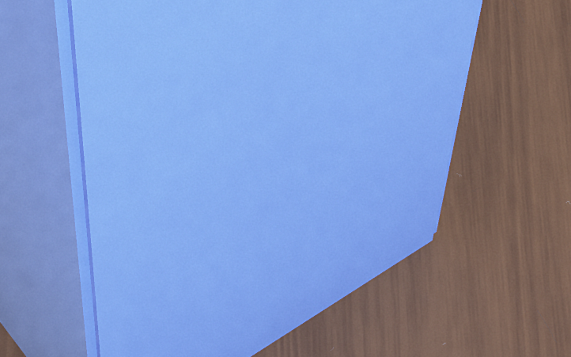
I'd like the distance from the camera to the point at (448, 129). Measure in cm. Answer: 119 centimeters.
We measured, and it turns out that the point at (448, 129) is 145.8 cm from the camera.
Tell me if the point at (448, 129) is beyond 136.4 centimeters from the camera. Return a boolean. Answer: True
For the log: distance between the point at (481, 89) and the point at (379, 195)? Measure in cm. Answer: 24.7 centimeters.
